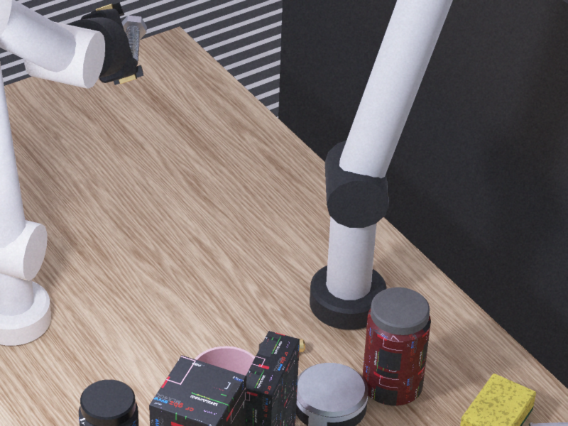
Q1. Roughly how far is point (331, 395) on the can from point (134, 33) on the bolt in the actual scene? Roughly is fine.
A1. approx. 0.6 m

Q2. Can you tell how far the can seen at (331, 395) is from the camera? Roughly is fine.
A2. approx. 1.9 m

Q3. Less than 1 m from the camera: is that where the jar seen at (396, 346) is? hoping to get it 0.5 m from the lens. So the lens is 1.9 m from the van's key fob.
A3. nope

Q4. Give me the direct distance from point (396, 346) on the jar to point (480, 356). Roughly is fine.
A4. approx. 0.2 m

